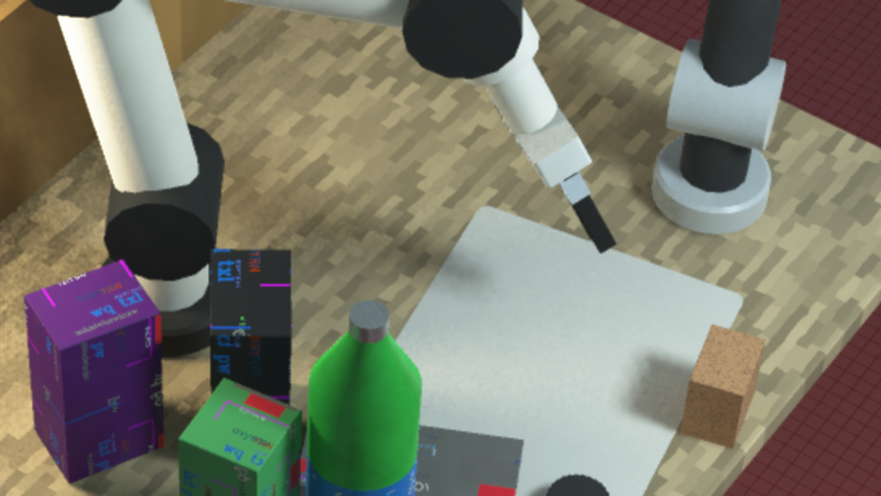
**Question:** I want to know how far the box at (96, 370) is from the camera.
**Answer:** ~2.39 metres

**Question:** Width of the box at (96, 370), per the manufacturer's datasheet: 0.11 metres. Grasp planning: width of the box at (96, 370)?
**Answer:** 0.11 metres

